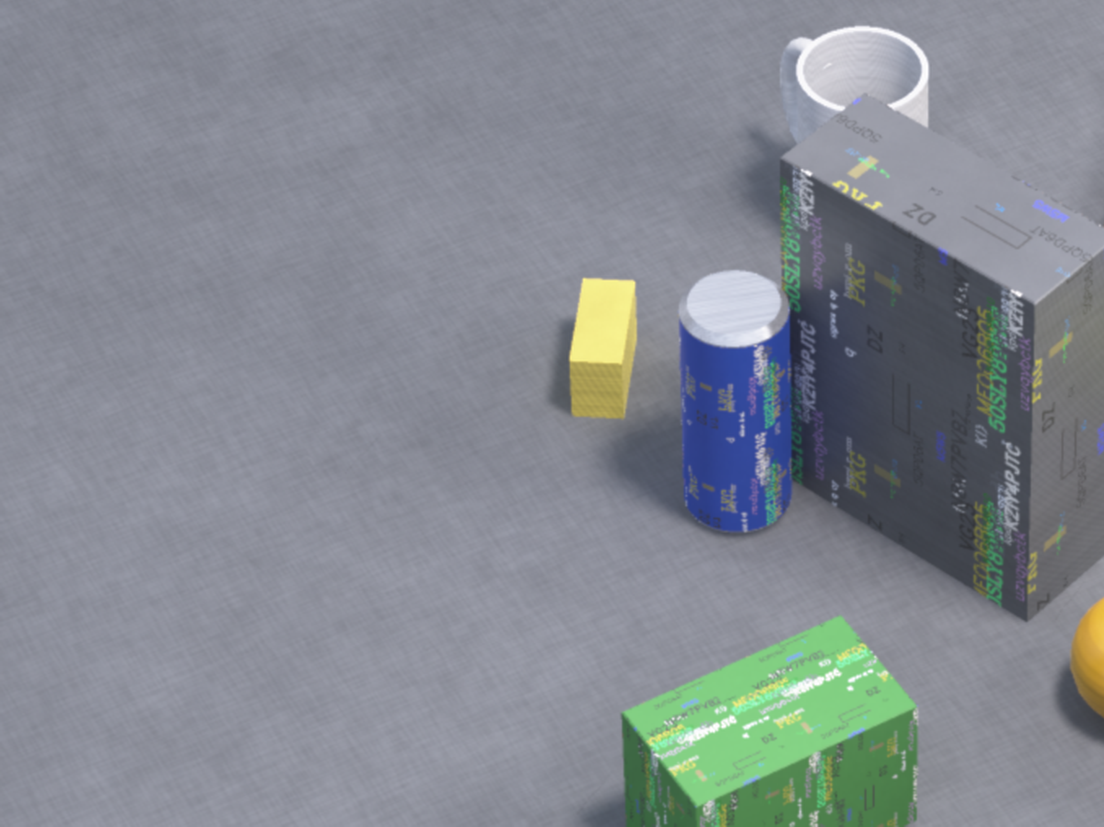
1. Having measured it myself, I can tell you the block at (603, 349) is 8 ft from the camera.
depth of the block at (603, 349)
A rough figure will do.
8 ft.
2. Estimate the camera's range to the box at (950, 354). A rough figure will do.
8 ft.
